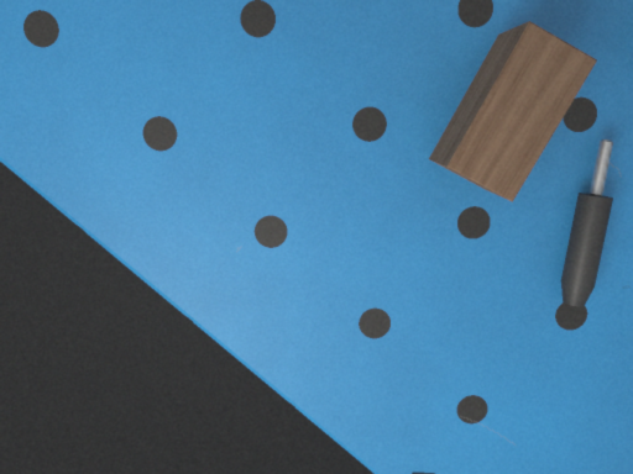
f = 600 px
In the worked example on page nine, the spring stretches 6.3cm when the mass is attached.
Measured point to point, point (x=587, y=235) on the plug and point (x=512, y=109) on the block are 5cm apart.
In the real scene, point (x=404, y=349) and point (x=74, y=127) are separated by 13cm, point to point.
